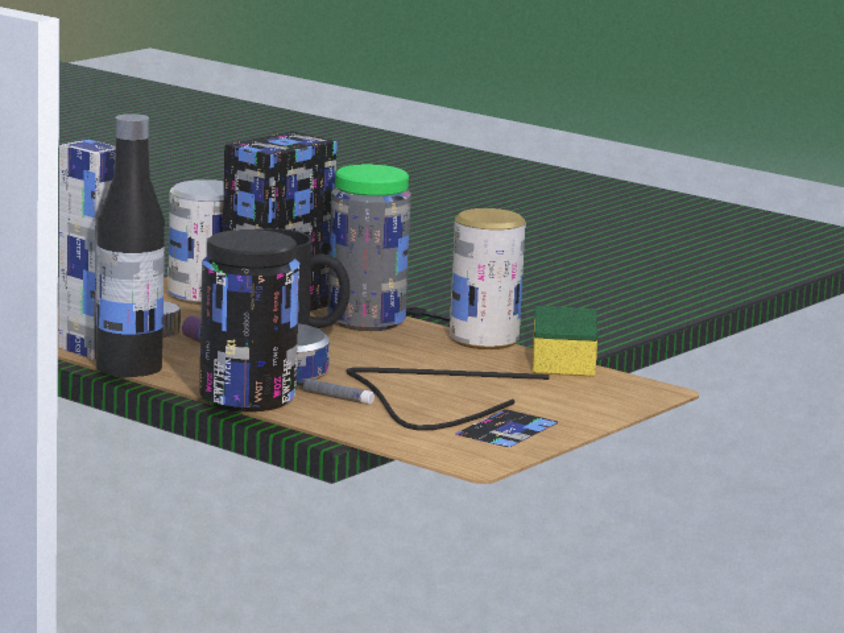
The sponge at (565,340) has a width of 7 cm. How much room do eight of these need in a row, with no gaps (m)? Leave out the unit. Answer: 0.56
